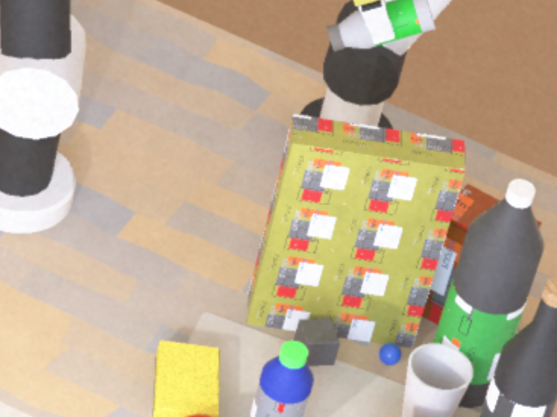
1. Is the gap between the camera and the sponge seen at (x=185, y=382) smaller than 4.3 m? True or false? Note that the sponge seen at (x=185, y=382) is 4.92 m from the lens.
False.
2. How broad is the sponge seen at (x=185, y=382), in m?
Around 0.09 m.
